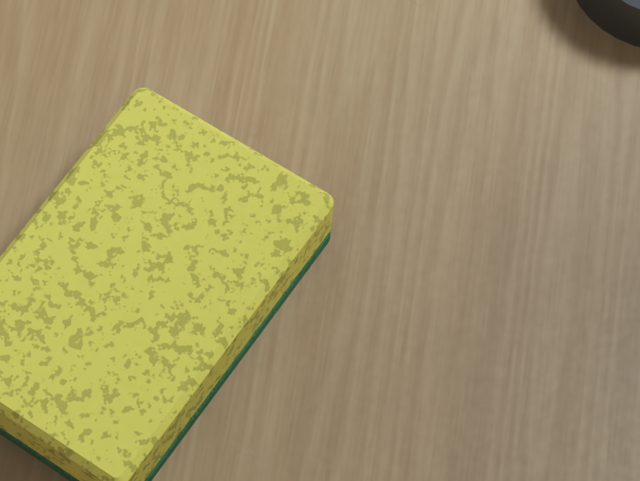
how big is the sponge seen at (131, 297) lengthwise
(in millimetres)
I'd say 112 mm.

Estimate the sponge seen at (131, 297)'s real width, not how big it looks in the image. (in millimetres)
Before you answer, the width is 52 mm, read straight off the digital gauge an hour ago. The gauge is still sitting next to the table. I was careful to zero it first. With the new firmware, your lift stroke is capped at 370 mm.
That's given as 52 mm.

